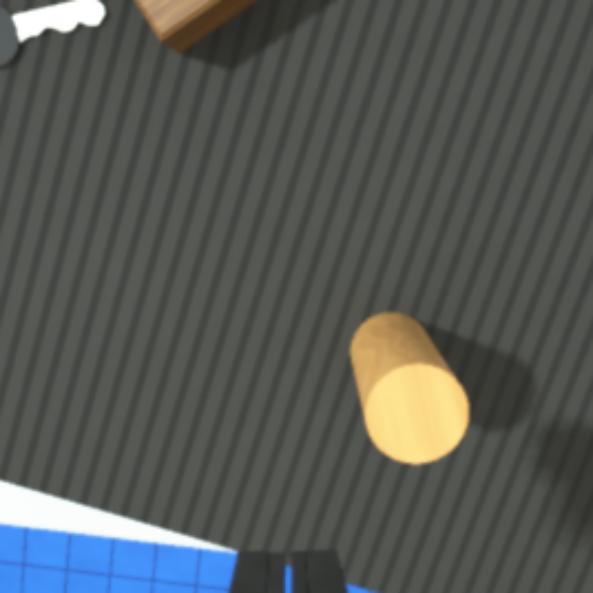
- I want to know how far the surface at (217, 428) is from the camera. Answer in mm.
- 332 mm
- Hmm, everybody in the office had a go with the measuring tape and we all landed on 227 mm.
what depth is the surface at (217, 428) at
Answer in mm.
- 227 mm
